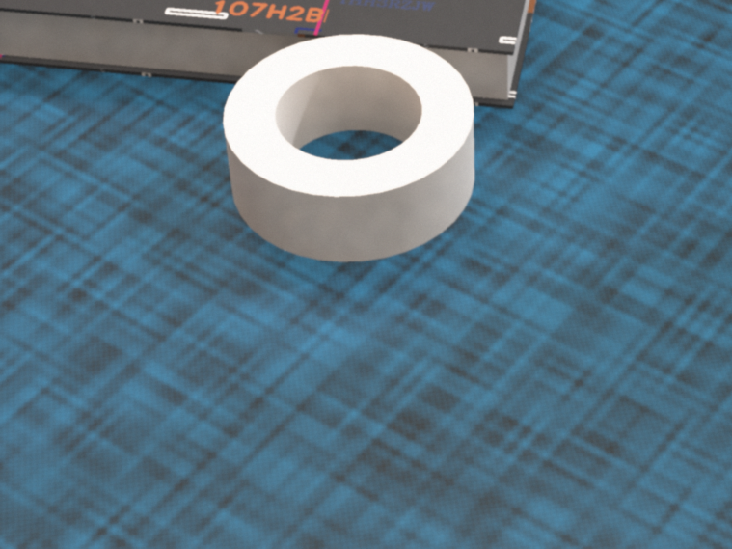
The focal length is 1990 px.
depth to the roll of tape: 411 mm
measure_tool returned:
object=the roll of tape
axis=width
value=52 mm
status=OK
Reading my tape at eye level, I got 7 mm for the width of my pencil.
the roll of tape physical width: 52 mm
